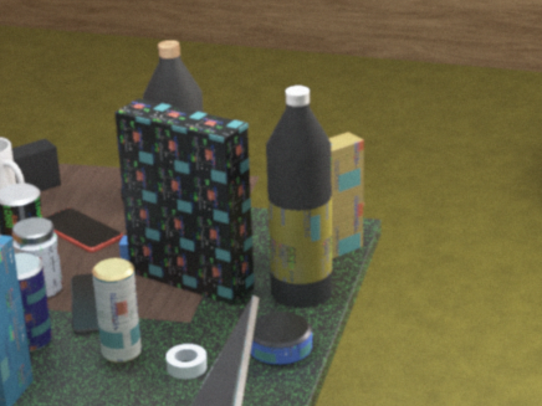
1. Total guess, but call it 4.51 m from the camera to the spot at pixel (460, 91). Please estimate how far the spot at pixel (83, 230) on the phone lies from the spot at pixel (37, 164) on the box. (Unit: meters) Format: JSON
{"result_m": 0.18}
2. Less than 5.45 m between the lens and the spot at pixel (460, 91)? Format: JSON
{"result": true}
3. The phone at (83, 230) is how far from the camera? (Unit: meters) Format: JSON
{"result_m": 2}
